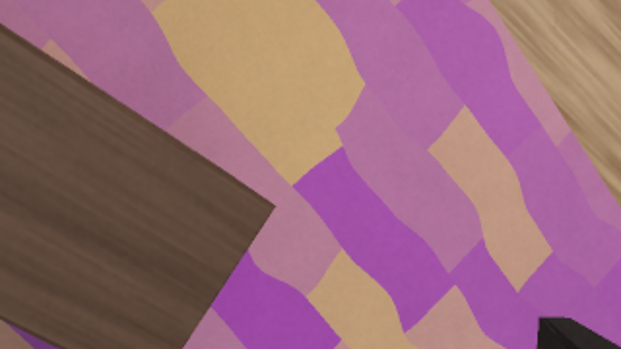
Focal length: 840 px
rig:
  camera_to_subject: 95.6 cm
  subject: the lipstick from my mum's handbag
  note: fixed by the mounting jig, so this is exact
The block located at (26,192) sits 15.8 cm from the camera.
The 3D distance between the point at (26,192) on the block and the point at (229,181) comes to 4.1 cm.
